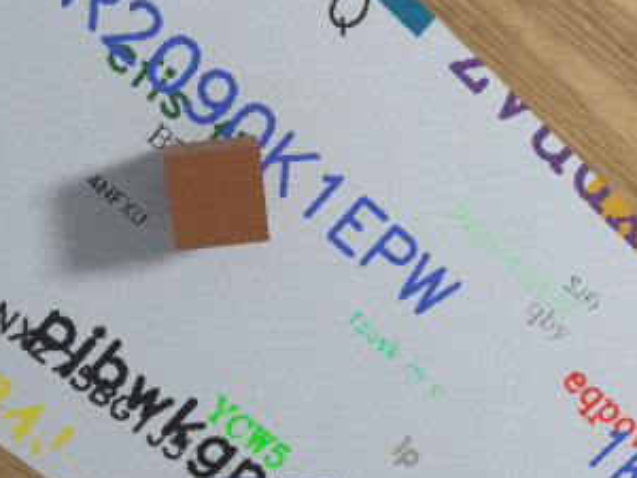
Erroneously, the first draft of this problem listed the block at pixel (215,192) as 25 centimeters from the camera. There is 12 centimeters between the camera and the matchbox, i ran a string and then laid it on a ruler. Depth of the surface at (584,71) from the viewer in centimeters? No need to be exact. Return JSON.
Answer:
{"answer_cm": 35}
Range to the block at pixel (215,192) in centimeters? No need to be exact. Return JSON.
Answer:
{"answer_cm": 31}
